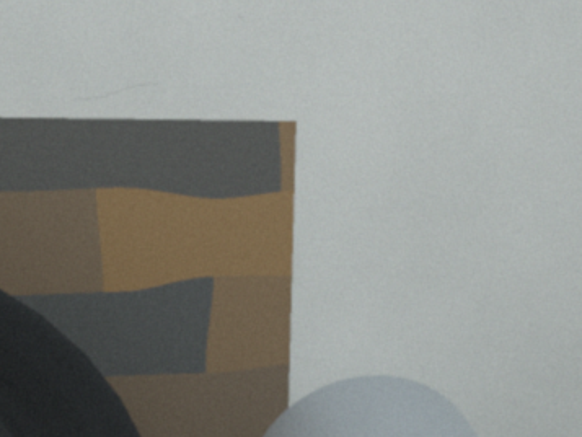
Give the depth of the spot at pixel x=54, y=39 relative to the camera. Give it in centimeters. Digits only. 20.5
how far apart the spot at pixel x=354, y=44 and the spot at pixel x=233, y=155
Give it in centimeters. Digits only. 4.8
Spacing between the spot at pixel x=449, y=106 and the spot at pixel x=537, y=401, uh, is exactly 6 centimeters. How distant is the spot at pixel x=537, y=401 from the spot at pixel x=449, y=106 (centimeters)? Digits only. 6
